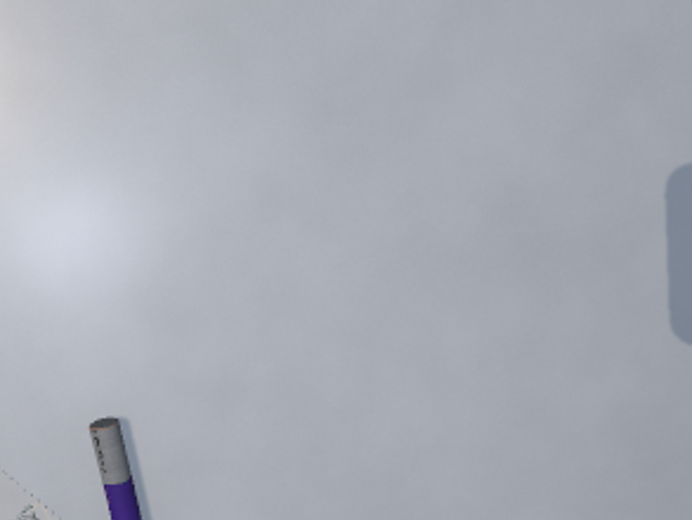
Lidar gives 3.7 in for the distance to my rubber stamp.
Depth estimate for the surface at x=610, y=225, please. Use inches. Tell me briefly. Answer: Looks like 10.5 in.
